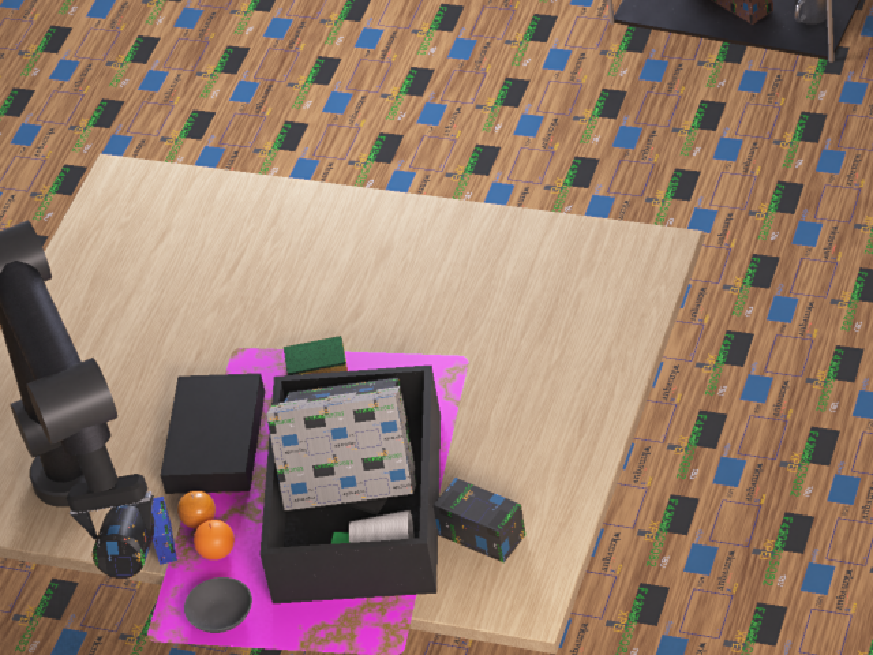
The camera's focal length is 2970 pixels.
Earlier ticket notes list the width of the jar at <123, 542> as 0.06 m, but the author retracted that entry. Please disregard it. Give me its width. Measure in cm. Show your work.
Distance ≈ 435.5 cm
Edges: (100, 532), (147, 549)
Apparent size = √((147 - 100)² + (549 - 532)²) = 50 px
True size = distance × apparent size / focal length = 435.5 × 50 / 2970 = 7.3 cm
